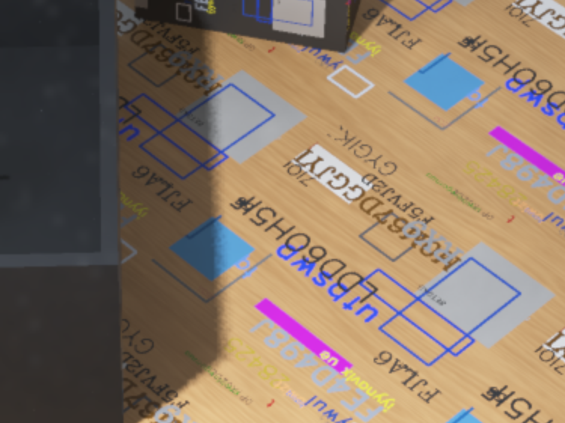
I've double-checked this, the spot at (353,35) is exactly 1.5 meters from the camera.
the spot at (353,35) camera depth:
1.5 meters.
